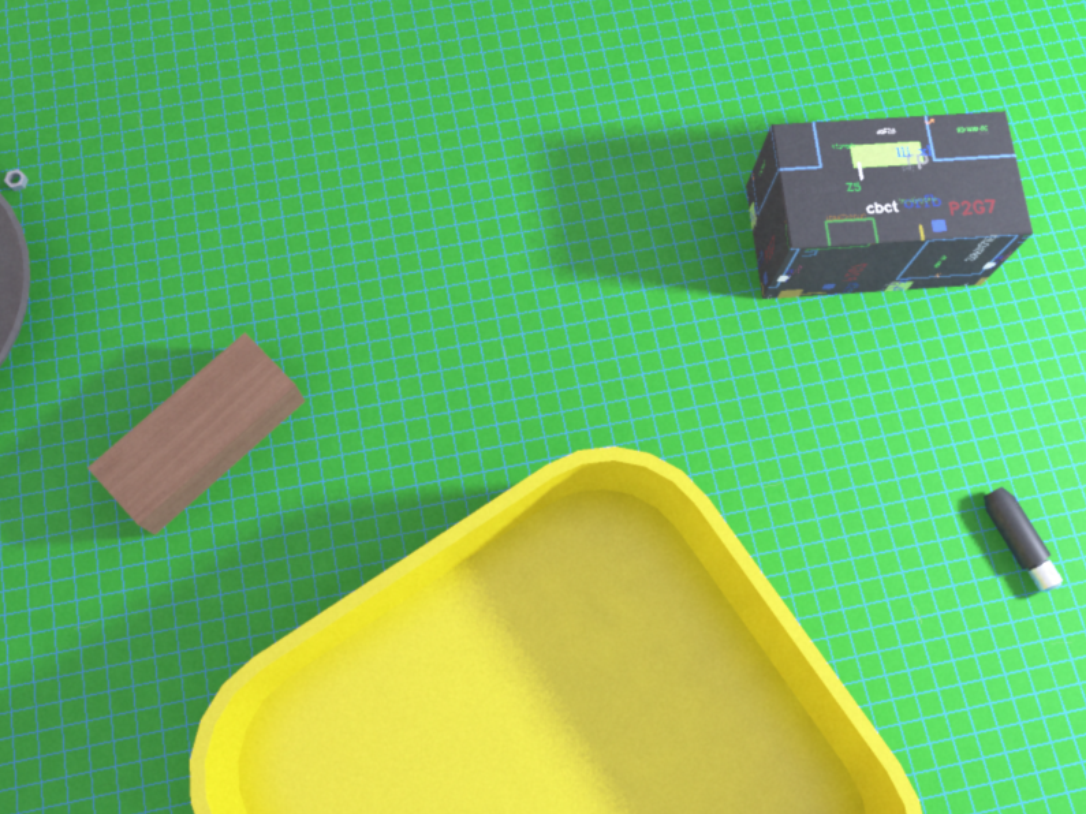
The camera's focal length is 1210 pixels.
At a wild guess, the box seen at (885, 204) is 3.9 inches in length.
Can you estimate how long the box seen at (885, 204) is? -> It's about 5.2 inches long.
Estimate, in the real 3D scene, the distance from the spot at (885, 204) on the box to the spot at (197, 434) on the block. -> About 13.8 inches.
